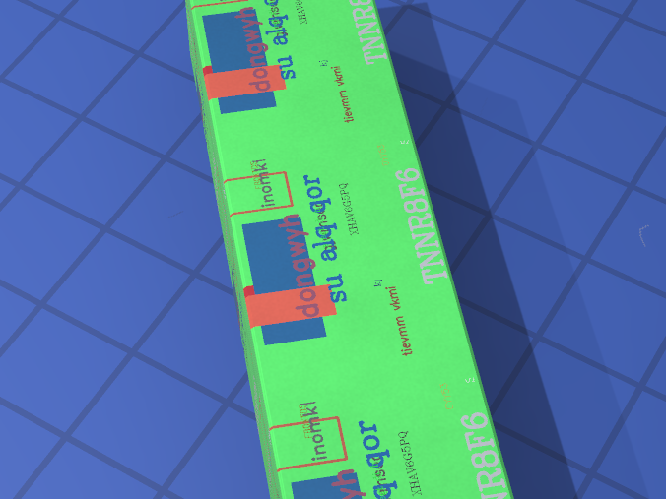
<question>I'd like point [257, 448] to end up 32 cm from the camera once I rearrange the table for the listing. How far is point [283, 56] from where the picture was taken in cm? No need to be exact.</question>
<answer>Approximately 39 cm.</answer>
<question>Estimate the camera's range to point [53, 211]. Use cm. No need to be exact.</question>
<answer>Approximately 41 cm.</answer>
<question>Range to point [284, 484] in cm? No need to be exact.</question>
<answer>Approximately 32 cm.</answer>
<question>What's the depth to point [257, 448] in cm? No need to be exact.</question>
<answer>Approximately 37 cm.</answer>
